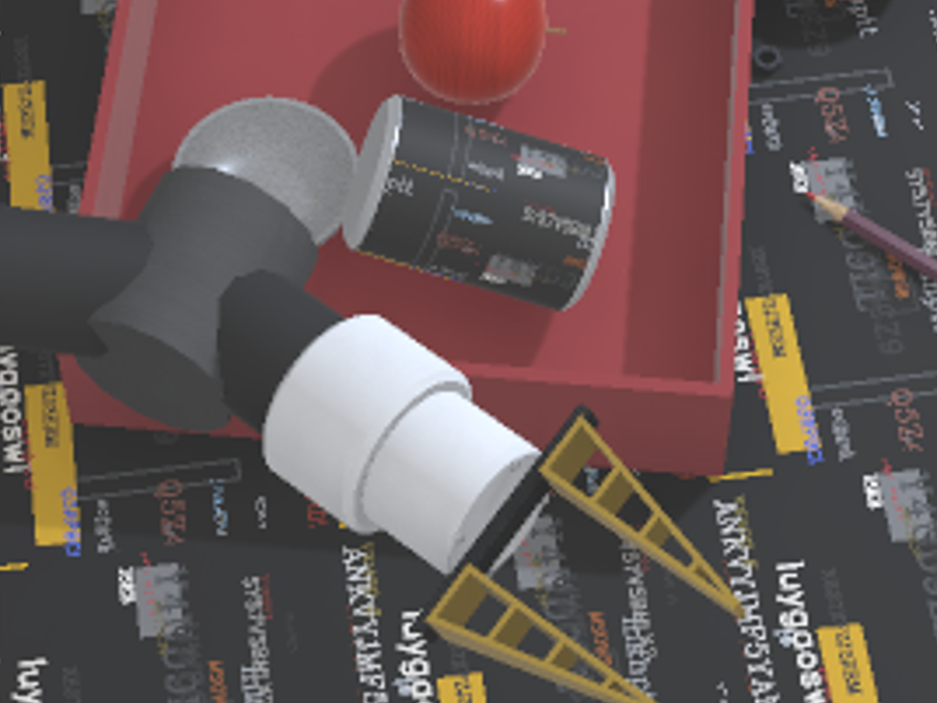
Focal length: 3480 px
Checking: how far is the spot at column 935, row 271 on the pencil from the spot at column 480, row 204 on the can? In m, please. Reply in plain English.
Estimated: 0.23m.
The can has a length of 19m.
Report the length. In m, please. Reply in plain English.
Roughly 0.12m. The 19m figure must have the wrong number or unit.
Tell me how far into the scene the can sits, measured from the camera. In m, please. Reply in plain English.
Depth: 1.57m.
